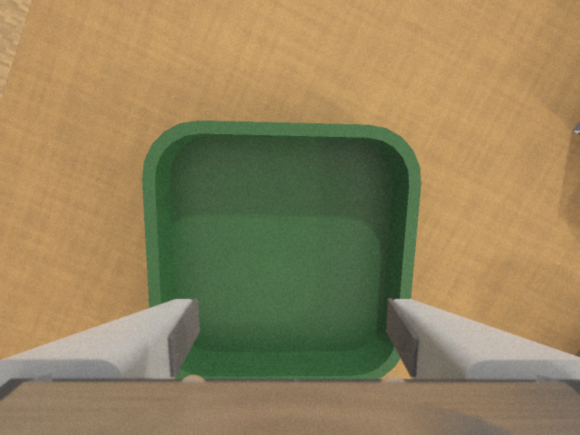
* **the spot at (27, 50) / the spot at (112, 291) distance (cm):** 16
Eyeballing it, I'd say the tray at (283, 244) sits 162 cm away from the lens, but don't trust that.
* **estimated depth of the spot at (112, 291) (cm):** 24
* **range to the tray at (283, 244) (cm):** 24
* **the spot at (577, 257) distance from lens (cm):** 25
